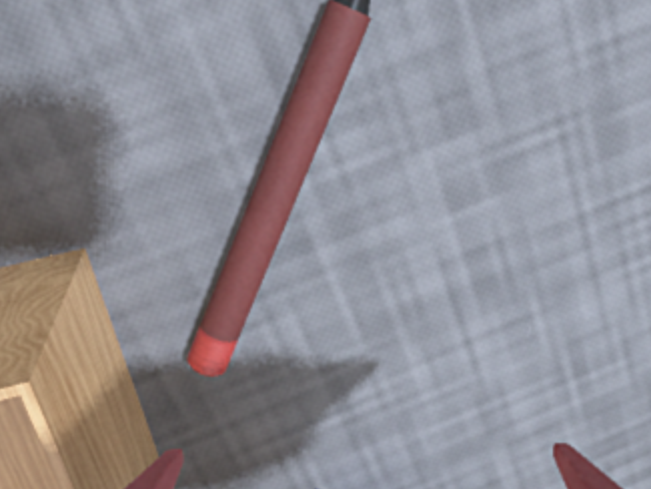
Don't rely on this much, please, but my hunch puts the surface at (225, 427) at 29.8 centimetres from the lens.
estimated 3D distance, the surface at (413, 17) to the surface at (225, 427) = 13.3 centimetres
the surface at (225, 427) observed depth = 21.8 centimetres
